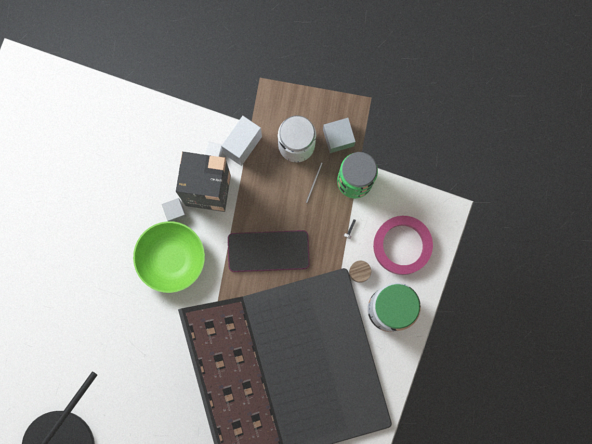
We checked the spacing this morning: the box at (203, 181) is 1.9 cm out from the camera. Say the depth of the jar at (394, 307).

1.88 meters

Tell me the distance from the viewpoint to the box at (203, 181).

That 1.9 cm doesn't fit this picture. I'd estimate 1.86 meters.

